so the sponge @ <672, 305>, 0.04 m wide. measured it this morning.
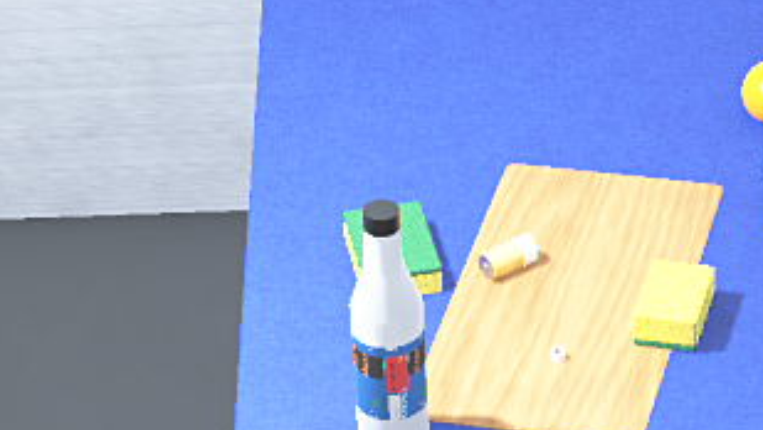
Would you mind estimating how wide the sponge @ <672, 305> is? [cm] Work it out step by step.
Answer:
Real size ≈ 4.0 cm (given)
So the width is 4.0 cm.
